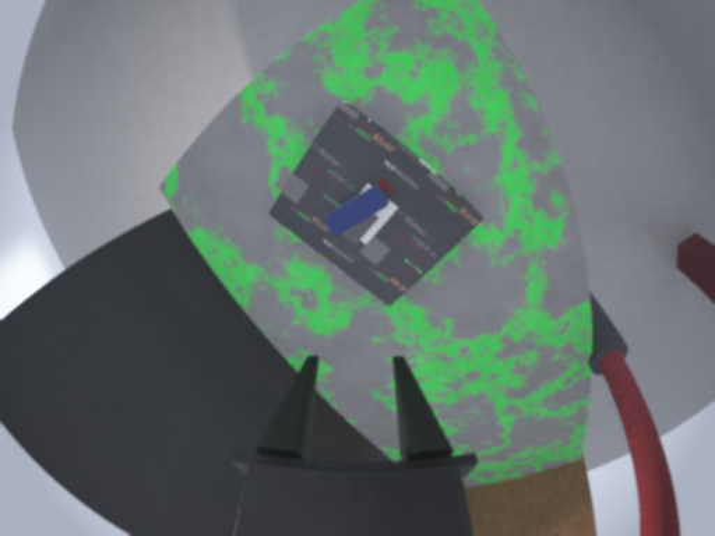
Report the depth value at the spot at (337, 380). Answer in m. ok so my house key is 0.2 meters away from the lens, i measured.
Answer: Close to 0.543 meters.
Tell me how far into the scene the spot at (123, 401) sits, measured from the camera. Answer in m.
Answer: Roughly 0.358 meters from the viewpoint.
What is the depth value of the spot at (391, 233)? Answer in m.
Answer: 0.343 meters, roughly.
